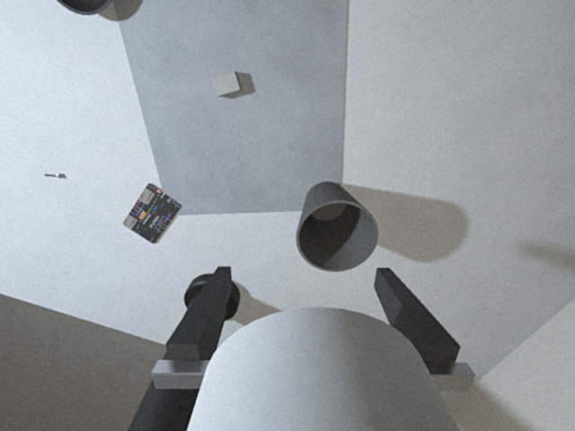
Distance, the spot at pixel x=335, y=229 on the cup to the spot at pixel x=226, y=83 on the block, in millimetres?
223 millimeters
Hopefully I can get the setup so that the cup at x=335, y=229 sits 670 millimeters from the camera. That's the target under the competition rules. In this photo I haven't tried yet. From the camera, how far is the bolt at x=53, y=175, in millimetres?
364 millimeters
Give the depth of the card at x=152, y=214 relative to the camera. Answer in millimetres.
386 millimeters
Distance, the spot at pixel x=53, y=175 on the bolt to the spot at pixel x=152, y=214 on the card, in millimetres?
138 millimeters
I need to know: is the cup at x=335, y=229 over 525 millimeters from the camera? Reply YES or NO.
NO
